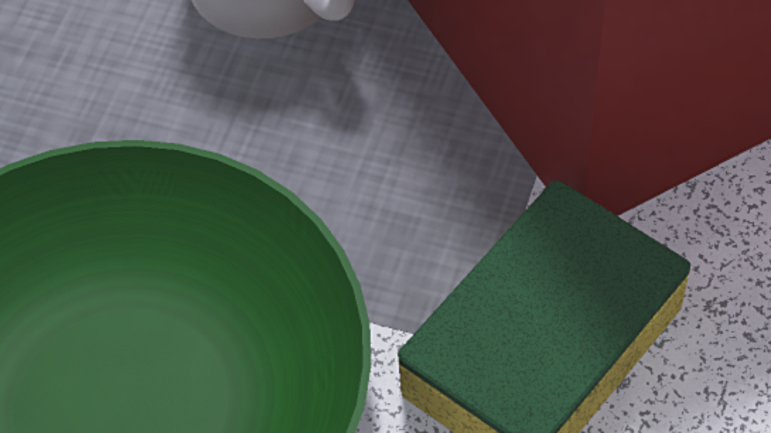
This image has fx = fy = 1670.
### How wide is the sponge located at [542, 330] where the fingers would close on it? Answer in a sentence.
I'd estimate 6.9 cm.

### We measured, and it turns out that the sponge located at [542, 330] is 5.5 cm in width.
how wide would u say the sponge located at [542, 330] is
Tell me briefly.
Based on your figure, 5.5 cm.

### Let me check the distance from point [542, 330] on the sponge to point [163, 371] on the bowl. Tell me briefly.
Straight line: 11.6 cm.

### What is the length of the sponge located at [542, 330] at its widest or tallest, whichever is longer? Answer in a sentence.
It's 8.2 cm long.

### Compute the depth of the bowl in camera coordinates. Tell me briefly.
50.5 cm.

